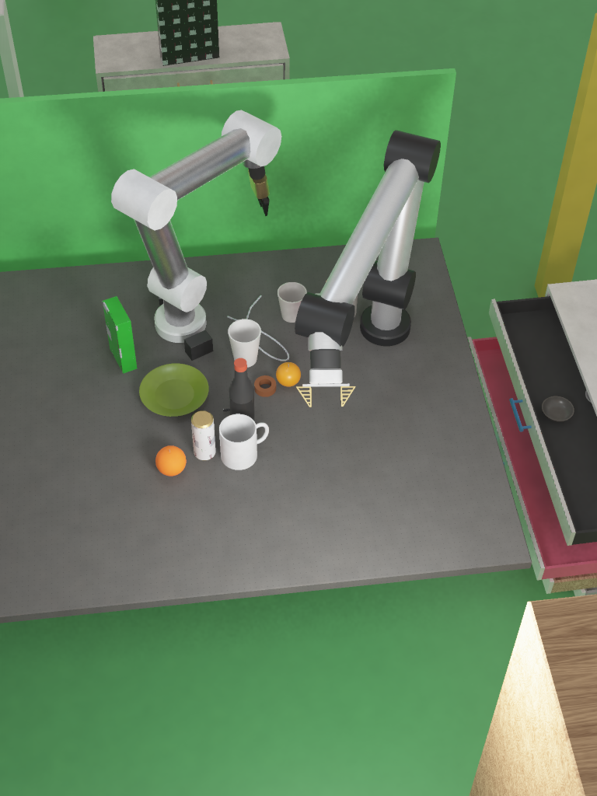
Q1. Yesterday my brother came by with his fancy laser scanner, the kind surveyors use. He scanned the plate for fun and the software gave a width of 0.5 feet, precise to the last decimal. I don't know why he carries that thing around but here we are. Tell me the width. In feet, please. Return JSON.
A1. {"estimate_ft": 0.5}

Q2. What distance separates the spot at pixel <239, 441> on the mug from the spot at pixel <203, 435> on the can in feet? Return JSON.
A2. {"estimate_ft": 0.4}

